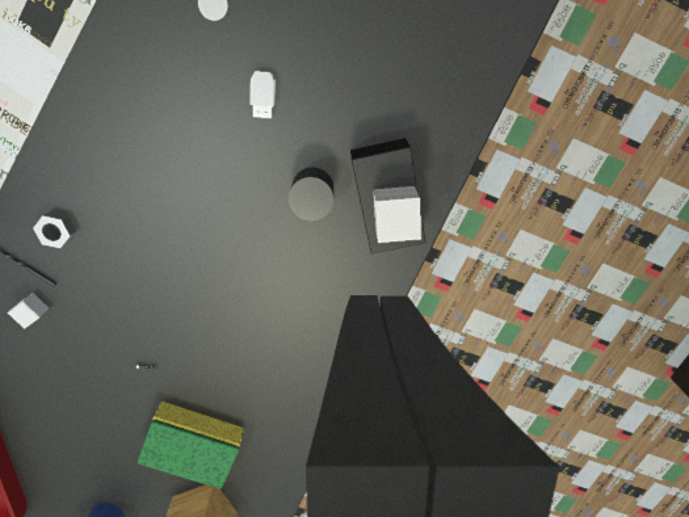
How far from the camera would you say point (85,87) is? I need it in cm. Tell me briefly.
I'd estimate 42.7 centimeters.

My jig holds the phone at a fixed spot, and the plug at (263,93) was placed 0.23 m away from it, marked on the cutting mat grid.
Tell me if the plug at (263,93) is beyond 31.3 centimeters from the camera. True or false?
false

